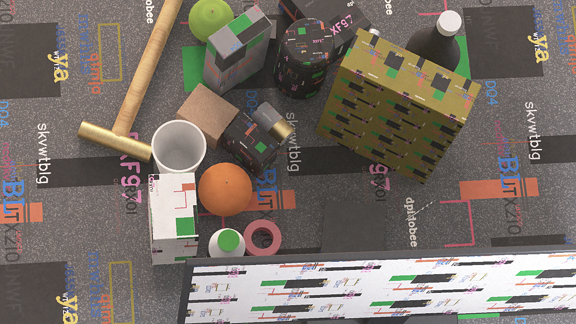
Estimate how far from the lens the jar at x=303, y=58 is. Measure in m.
The jar at x=303, y=58 sits about 2.06 meters away.
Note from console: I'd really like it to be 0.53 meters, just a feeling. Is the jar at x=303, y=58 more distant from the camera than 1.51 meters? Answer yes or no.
Yes.
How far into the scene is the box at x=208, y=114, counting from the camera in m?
Depth: 2.13 meters.
